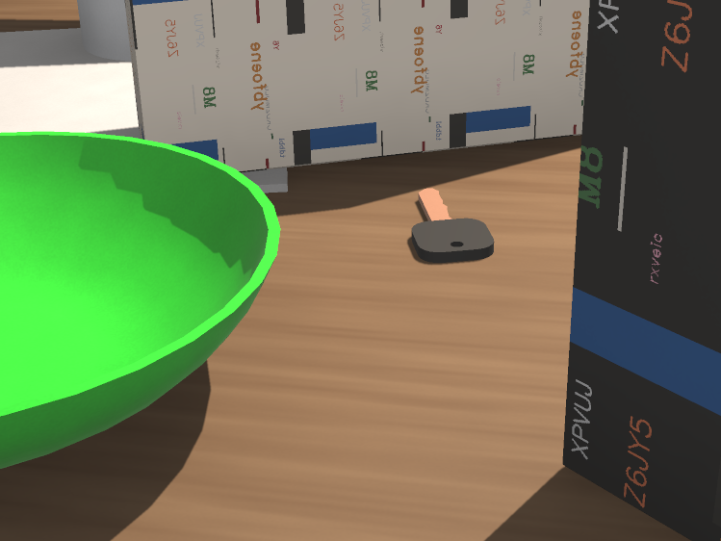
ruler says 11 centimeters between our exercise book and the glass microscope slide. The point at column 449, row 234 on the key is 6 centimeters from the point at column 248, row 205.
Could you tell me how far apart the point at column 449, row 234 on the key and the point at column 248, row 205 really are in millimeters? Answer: 60 mm
